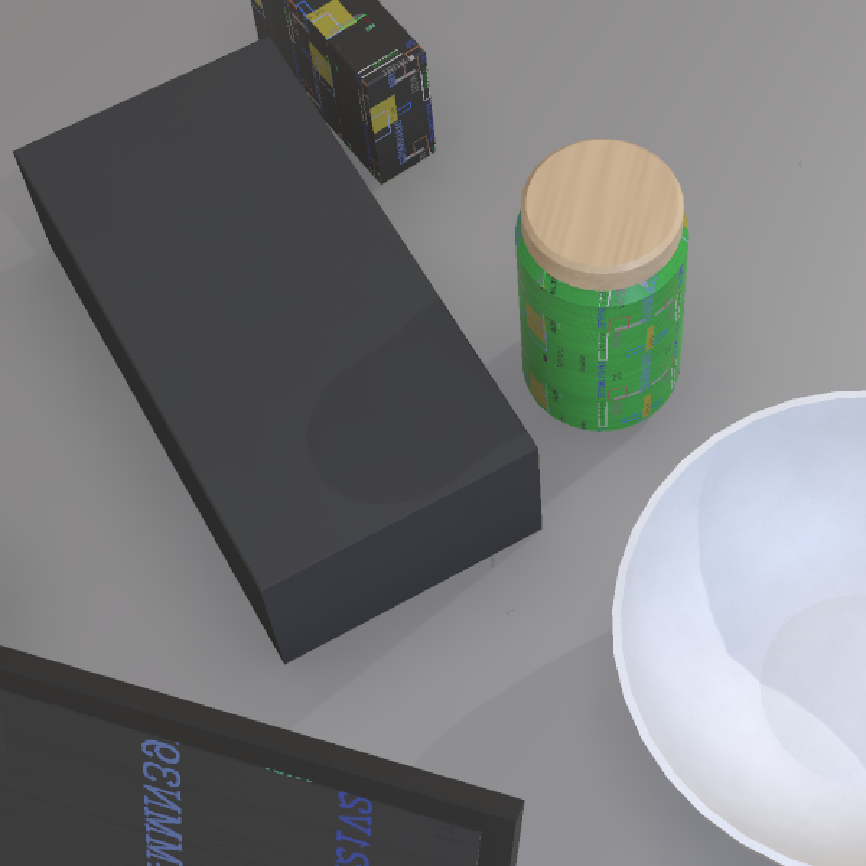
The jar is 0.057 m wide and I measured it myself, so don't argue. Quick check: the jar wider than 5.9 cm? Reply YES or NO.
NO
